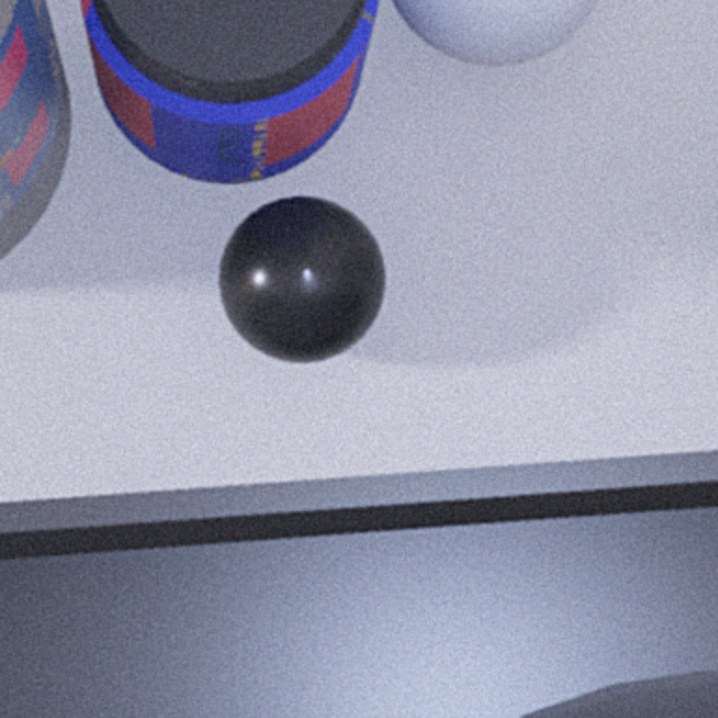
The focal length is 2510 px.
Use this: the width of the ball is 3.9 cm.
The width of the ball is 3.9 cm.
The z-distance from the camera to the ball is 57.9 cm.
